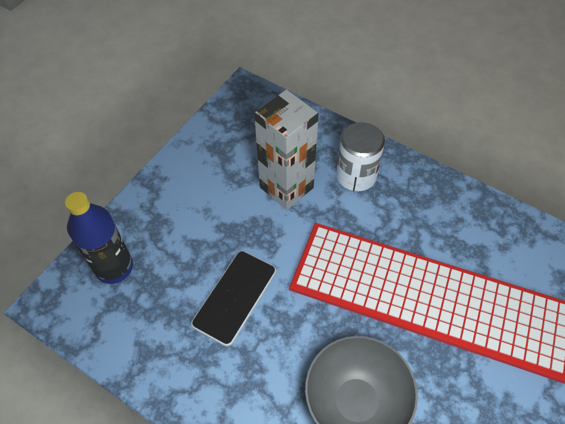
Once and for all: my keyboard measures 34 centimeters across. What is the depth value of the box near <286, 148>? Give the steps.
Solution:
True size ≈ 9.5 cm
Edges: (257, 151), (315, 147)
Size in pixels = √((315 - 257)² + (151 - 147)²) = 58 px
Focal length ≈ 580 px
Depth = focal length · true size / size in pixels = 580 · 9.5 / 58 = 95.0 cm
